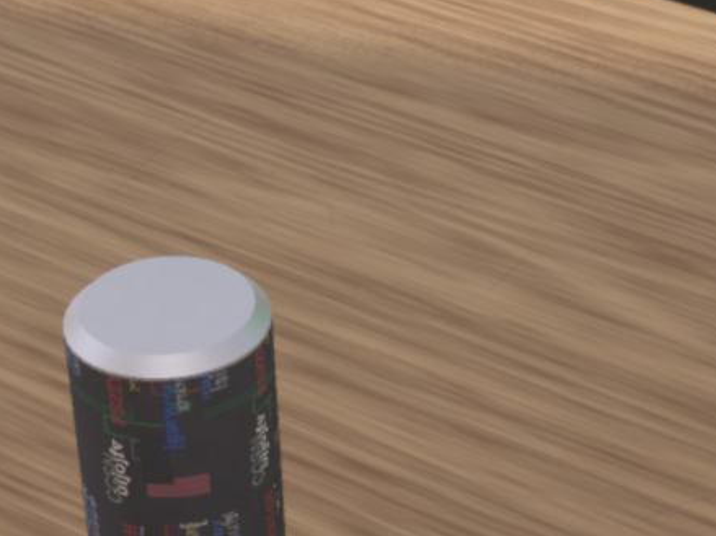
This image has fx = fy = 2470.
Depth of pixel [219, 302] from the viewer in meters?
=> 0.631 m
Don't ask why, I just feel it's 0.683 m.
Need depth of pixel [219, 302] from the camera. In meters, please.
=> 0.631 m
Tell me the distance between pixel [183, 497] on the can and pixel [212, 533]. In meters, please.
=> 0.015 m
